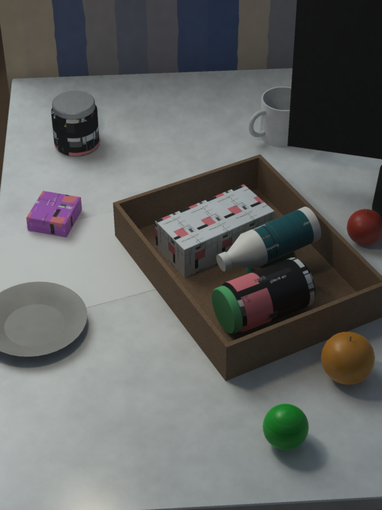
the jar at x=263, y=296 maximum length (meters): 0.17
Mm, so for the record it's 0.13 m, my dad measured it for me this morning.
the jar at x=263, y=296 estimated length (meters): 0.13
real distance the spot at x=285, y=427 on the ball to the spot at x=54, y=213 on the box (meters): 0.5
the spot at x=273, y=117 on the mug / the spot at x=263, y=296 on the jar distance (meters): 0.4
